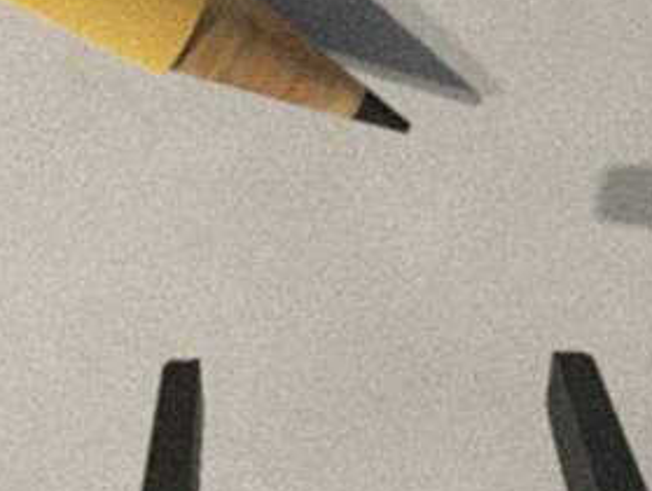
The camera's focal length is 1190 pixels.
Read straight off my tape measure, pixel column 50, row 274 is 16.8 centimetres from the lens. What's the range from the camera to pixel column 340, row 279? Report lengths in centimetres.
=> 16.8
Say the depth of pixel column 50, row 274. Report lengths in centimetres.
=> 16.8
